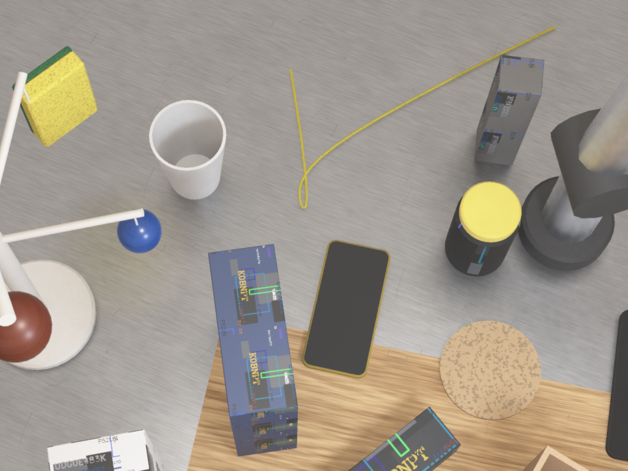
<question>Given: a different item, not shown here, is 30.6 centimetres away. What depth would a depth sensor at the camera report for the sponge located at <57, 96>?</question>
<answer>118.1 centimetres.</answer>
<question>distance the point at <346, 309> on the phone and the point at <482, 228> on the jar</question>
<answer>17.8 centimetres.</answer>
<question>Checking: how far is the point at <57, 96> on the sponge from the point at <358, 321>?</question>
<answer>39 centimetres.</answer>
